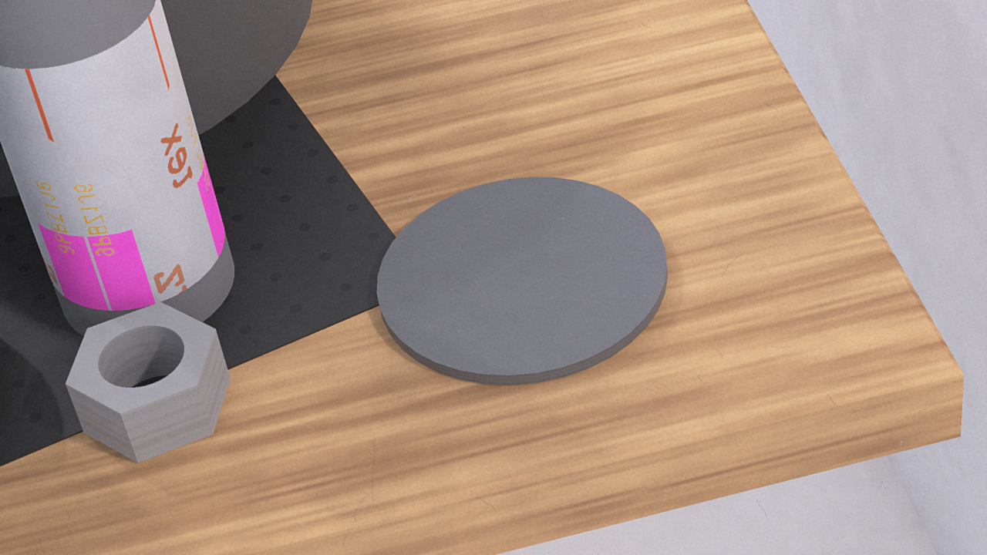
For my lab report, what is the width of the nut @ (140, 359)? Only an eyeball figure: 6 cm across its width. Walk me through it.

Depth ~ 56.9 cm
Edge pixels: (75, 408), (223, 355)
Size in the image = sqrt((223 - 75)**2 + (408 - 355)**2) = 157 px
Focal length ~ 2010 px
True size = depth * size in the image / focal length = 56.9 * 157 / 2010 = 4.4 cm
